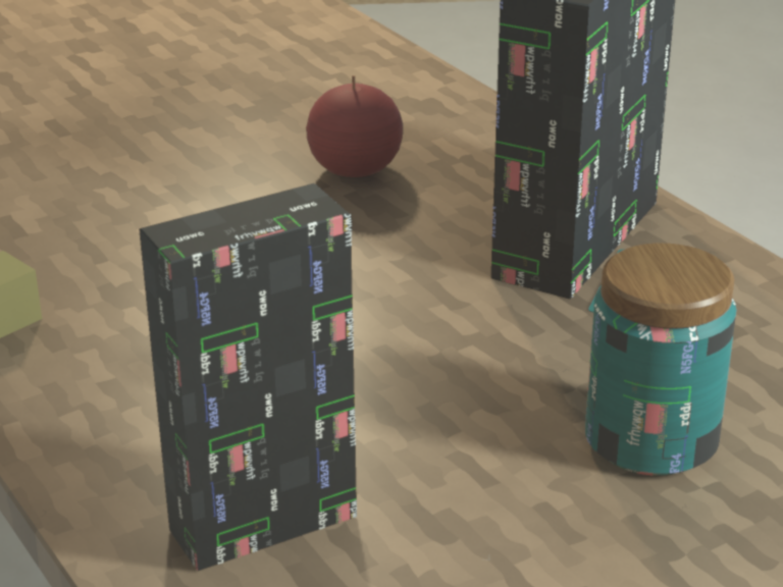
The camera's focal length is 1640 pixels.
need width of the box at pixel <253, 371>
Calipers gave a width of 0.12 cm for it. It looks closer to 10 cm, so I'd double-check that 0.12 cm.
